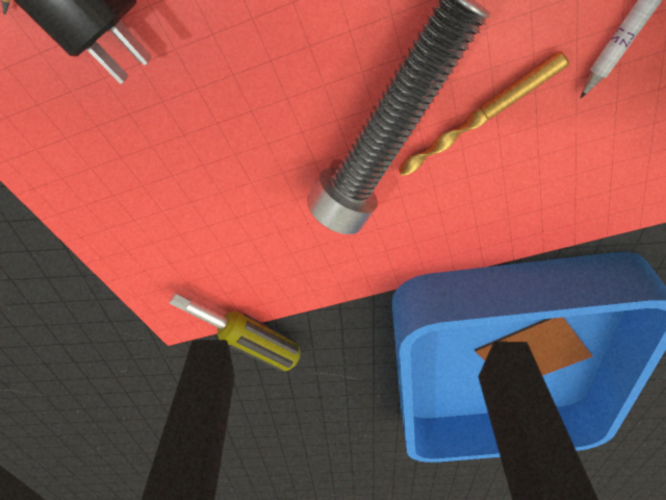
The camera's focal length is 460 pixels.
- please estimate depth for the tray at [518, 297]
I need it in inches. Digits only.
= 10
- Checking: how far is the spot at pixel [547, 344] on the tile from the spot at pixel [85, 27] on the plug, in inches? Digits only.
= 12.5
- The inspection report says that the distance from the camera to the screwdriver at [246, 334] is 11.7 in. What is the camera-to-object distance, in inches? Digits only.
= 11.7
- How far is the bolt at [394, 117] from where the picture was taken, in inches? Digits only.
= 7.5
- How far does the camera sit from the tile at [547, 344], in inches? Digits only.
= 13.1
